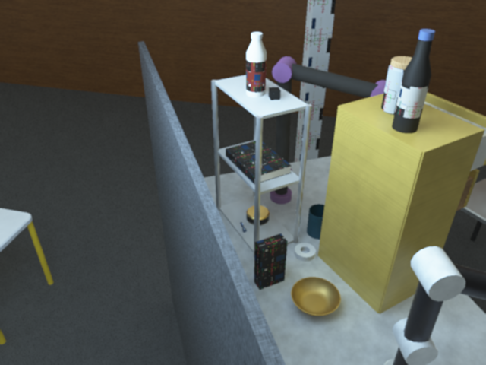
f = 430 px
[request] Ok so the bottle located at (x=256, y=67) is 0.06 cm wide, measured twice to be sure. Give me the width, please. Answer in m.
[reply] It looks closer to 0.06 m, so I'd double-check that 0.06 cm.
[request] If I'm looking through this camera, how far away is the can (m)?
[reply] 1.57 m
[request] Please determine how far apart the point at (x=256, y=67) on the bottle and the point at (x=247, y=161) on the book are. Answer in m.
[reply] 0.32 m
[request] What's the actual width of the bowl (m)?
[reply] 0.14 m
